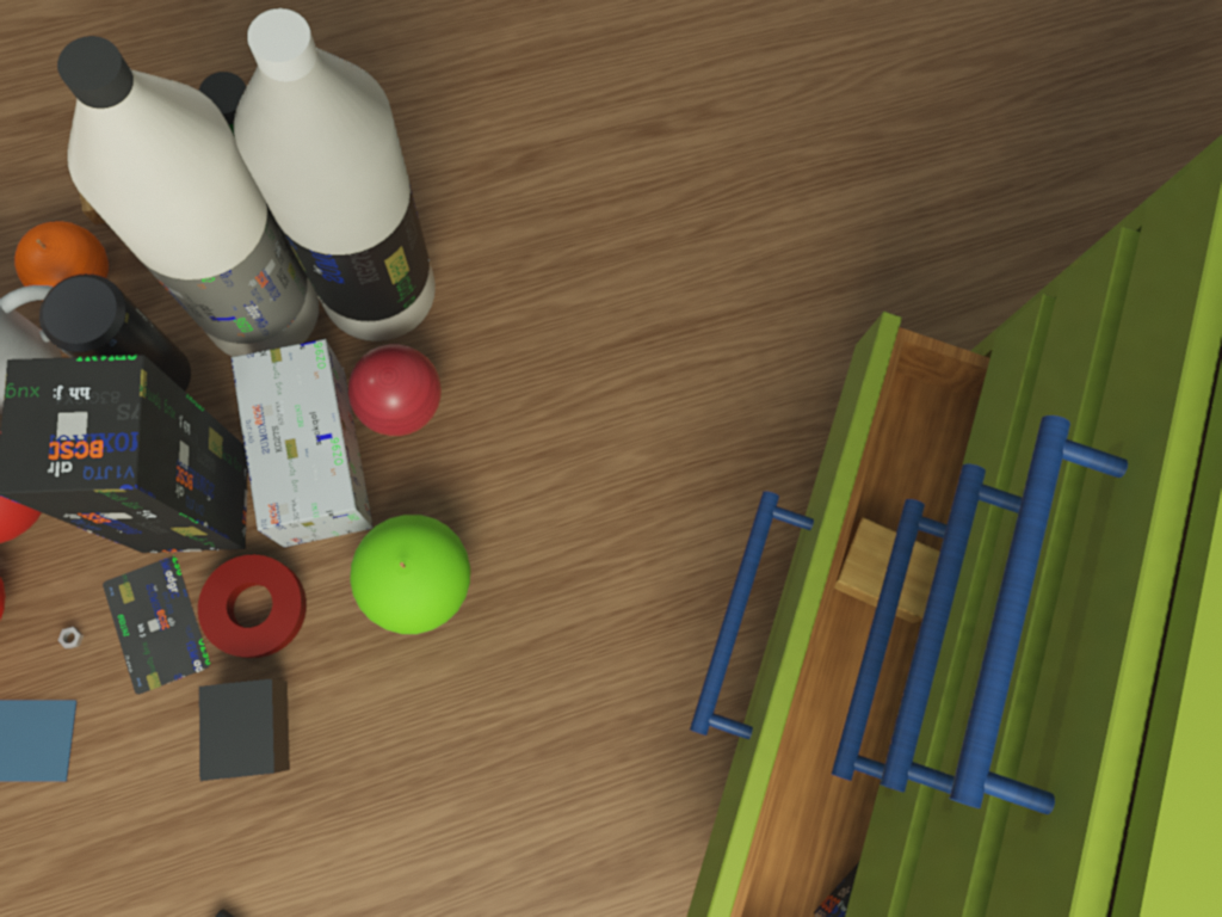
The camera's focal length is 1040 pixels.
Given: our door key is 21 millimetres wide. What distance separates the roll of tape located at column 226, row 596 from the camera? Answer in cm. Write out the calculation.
Physical size ~ 7.4 cm
Edges: (198, 606), (306, 606)
Size in the image = 306 - 198 = 108 px
Depth = focal length * physical size / size in the image = 1040 * 7.4 / 108 = 71.3 cm
